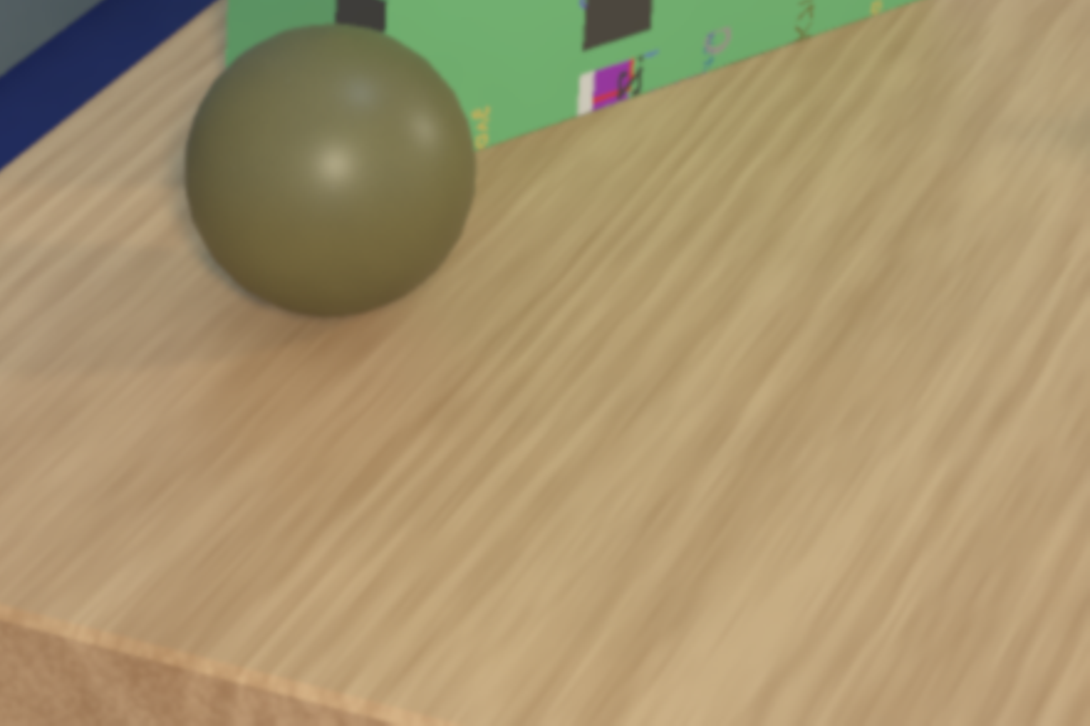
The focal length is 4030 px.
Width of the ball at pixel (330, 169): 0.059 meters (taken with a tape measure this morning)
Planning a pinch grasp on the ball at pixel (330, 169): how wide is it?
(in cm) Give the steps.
True size = 5.9 cm (from the question)
There's nothing to calculate: the width is 5.9 cm.
